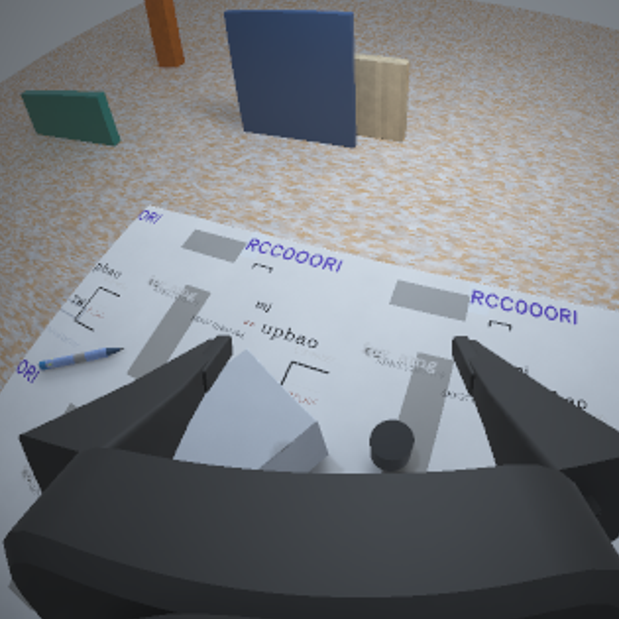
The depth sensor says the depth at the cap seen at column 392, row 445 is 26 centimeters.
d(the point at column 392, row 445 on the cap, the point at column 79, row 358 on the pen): 27.1 centimeters
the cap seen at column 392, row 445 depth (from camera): 26 centimeters
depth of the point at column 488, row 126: 176.9 centimeters
